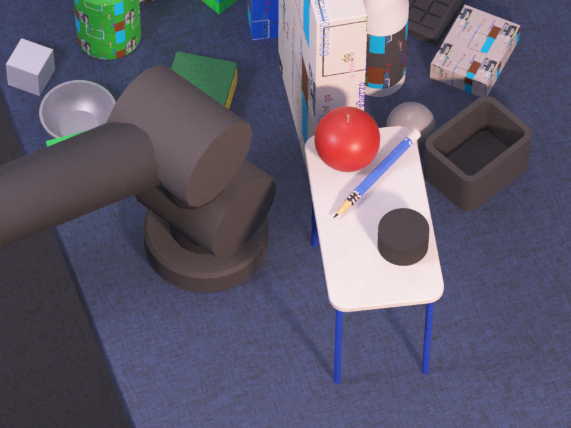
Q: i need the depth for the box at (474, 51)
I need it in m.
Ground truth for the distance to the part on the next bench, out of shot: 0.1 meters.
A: 3.78 meters, roughly.
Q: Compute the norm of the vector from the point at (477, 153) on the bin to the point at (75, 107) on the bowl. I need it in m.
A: That's roughly 0.44 meters.
